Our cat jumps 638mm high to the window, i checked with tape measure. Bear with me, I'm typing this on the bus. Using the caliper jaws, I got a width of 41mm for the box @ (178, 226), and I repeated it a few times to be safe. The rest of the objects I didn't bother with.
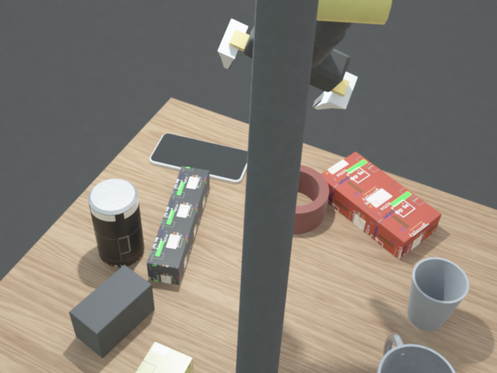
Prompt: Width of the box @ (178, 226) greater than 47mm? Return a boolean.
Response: False

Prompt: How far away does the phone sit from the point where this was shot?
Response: 853mm

